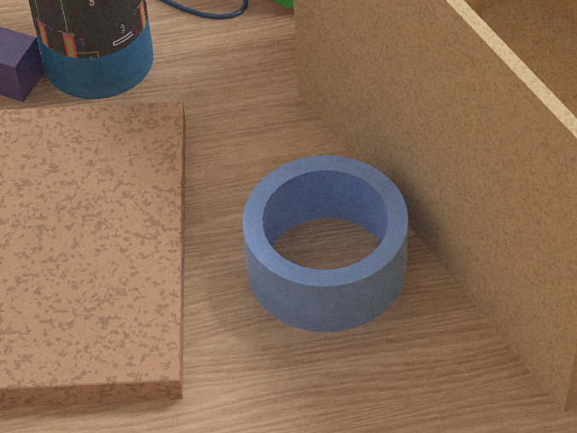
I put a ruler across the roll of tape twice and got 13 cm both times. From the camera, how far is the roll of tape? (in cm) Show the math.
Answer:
Physical size = 13.0 cm (as stated)
Opposite edges: (245, 243), (406, 243)
Size in the image = 406 − 245 = 161 px
Focal length ≈ 1620 px
Distance = focal length × physical size / size in the image = 1620 × 13.0 / 161 = 130.8 cm
